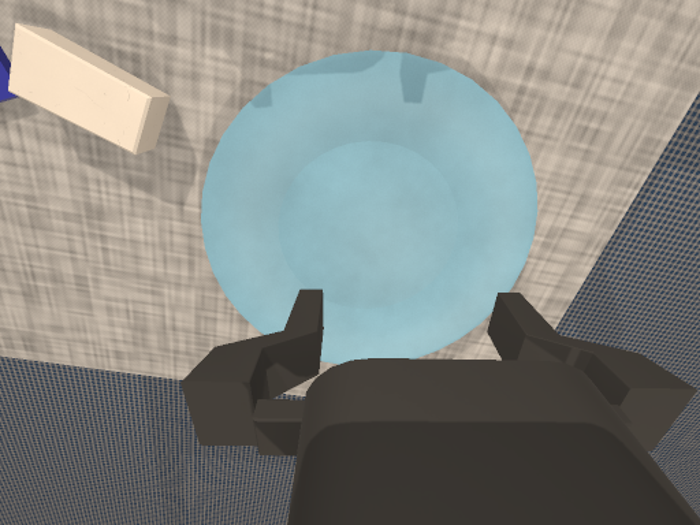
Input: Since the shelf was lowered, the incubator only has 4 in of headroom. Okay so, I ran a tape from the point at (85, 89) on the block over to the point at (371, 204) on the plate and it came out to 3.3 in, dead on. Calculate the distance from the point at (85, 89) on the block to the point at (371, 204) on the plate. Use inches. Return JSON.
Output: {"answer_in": 3.3}
